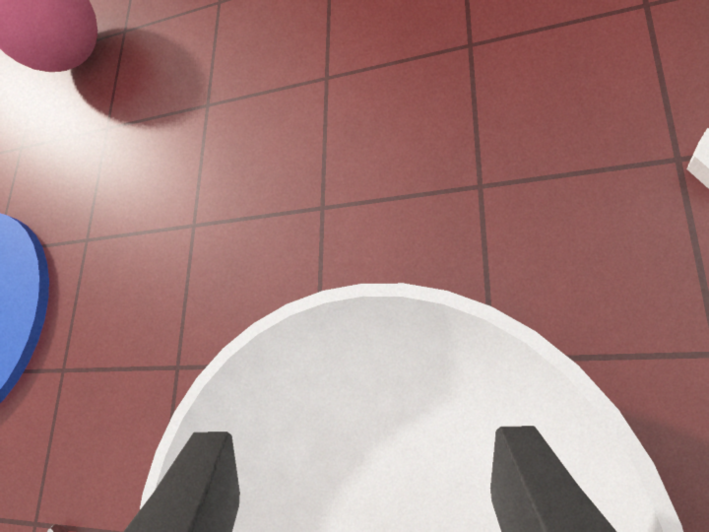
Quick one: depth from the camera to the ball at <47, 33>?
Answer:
0.18 m
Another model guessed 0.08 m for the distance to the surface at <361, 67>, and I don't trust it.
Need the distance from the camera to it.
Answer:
0.16 m
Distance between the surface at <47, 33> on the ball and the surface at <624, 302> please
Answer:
0.21 m
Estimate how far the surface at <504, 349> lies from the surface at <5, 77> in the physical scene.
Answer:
0.25 m
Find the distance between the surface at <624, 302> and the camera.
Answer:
0.11 m
